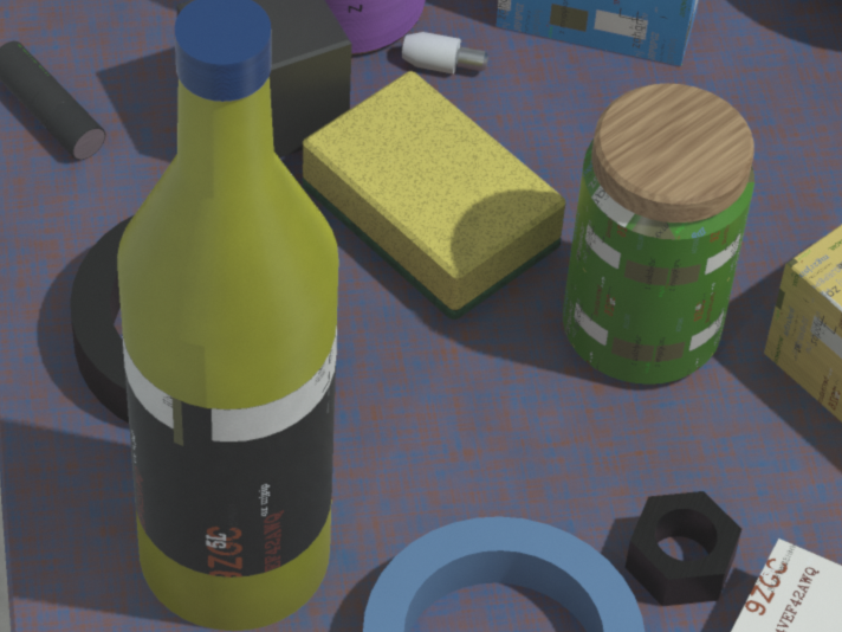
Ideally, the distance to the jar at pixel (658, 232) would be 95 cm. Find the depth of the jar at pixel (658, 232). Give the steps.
Physical size: about 6.5 cm
Opposite edges: (576, 217), (739, 249)
Size in pixels = sqrt((739 - 576)^2 + (249 - 217)^2) = 166 px
Focal length: about 2730 px
Distance = focal length * physical size / size in pixels = 2730 * 6.5 / 166 = 106.9 cm
